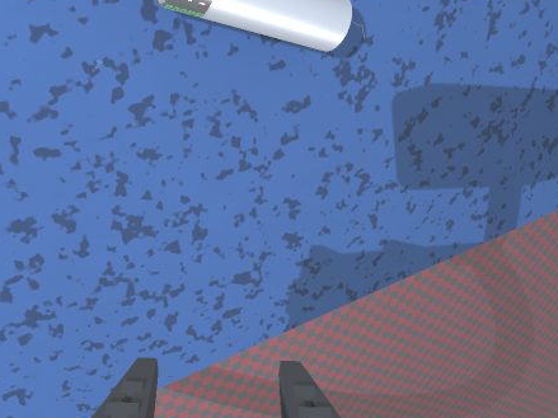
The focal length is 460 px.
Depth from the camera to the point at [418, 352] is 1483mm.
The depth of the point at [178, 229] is 202mm.
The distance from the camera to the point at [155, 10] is 162mm.
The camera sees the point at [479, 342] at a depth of 1628mm.
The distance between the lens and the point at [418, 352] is 1483mm.
